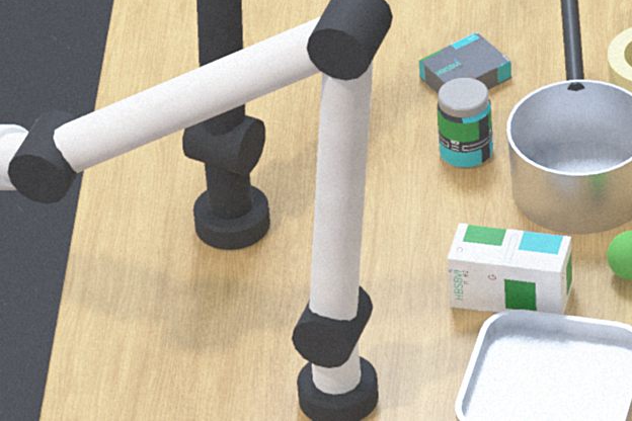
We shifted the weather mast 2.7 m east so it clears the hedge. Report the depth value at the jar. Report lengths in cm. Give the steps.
Real size: about 6.3 cm
Endpoints: (437, 124), (491, 121)
Size in pixels = sqrt((491 - 437)^2 + (124 - 121)^2) = 54 px
Focal length: about 4270 px
Depth = focal length * real size / size in pixels = 4270 * 6.3 / 54 = 498.2 cm
